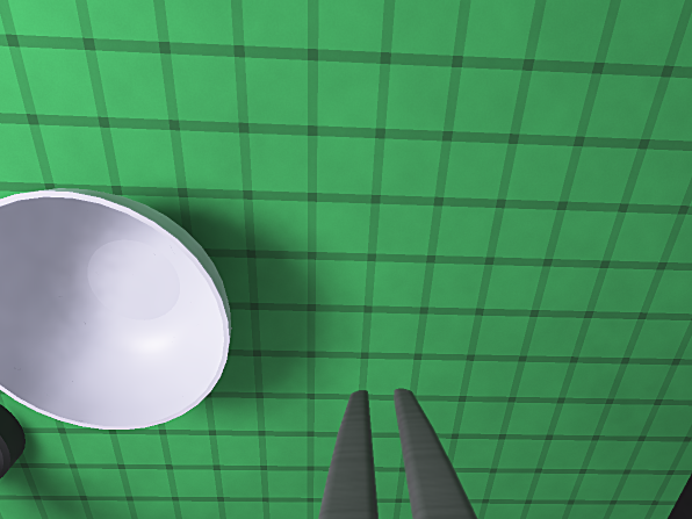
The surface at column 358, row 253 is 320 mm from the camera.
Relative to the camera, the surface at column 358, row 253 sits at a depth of 320 mm.
